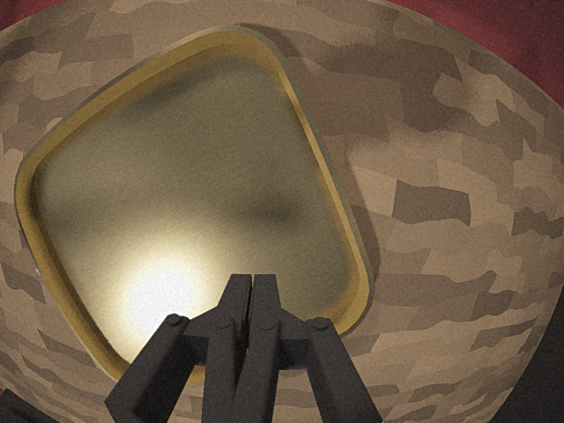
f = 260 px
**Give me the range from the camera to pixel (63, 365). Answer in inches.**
The depth is 8.1 inches.

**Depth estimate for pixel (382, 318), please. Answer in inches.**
I'd say 8.6 inches.

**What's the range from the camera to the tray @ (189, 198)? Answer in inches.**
Roughly 7.3 inches.

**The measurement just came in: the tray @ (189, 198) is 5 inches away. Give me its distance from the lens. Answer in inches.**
According to the information above, 5 inches.

